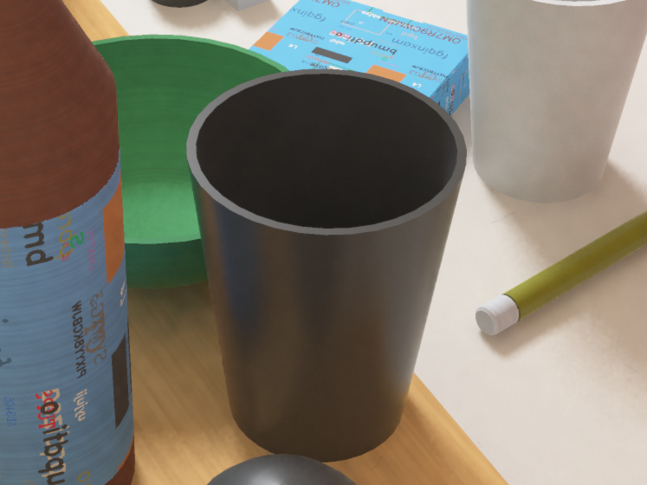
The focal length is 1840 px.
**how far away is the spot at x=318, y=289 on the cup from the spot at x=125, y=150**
205 millimeters

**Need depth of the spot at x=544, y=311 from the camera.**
691 millimeters

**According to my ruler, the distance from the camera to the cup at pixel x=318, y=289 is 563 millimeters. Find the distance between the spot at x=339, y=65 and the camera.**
771 millimeters

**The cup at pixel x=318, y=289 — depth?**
563 millimeters

